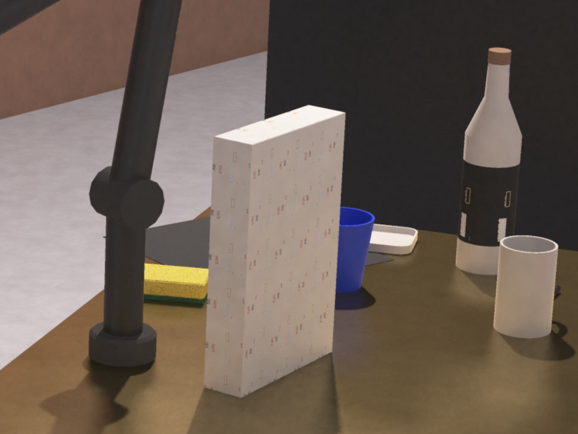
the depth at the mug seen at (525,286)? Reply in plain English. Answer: I'd estimate 9 feet.
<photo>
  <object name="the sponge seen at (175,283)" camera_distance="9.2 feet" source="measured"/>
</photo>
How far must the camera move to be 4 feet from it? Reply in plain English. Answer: That comes to 5.2 feet.
